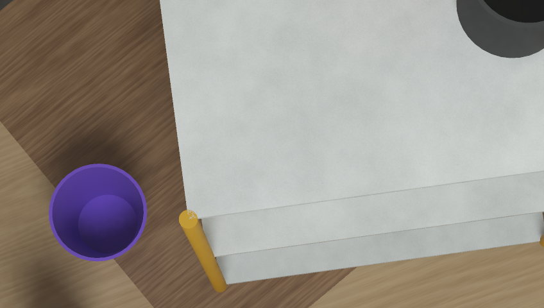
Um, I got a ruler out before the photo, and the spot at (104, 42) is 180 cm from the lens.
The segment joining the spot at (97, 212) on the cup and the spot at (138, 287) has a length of 8 cm.
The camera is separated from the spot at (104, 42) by 180 cm.
